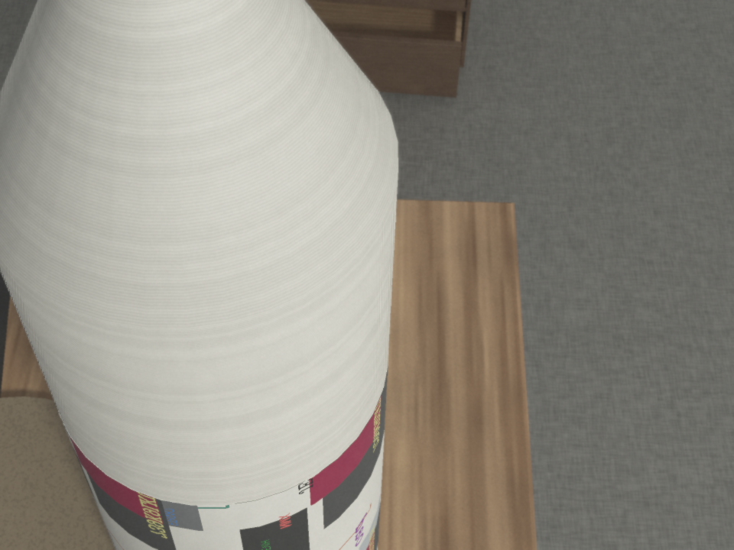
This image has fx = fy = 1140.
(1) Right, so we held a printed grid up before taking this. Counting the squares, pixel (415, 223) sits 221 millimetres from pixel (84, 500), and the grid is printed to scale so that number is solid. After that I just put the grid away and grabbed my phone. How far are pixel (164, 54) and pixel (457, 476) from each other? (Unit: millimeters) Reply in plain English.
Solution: It comes to 337 millimetres.
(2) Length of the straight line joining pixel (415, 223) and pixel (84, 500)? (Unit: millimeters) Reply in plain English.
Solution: It comes to 221 millimetres.
